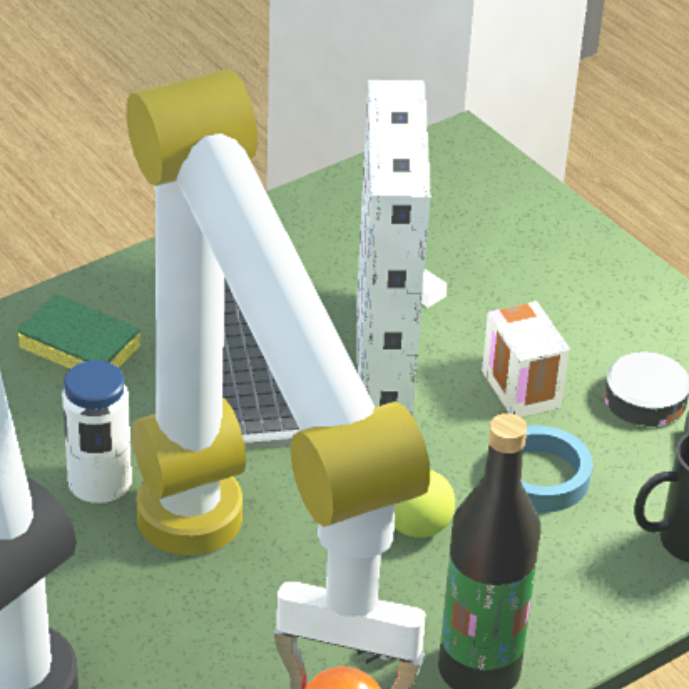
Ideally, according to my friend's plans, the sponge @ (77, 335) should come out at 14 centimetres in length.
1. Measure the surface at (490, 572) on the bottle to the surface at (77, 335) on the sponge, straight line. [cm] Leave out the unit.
63
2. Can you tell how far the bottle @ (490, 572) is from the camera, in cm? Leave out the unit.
188
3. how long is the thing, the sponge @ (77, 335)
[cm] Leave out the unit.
12
